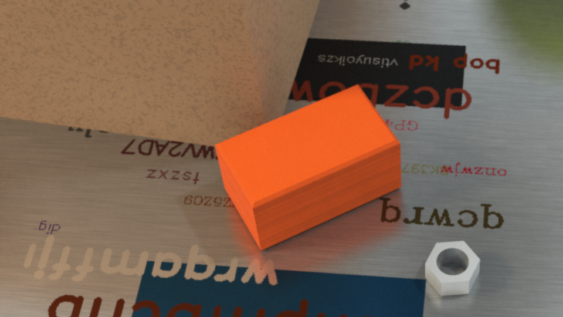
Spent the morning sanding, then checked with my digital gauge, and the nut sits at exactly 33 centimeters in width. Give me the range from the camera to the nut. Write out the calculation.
33 centimeters can't be right, so I'll go by the picture.
True span ≈ 1.8 cm
Endpoints: (425, 270), (479, 266)
Span in the image = √((479 - 425)² + (270 - 266)²) = 54 px
Focal length ≈ 1160 px
Distance = focal length × true span / span in the image = 1160 × 1.8 / 54 = 38.7 cm
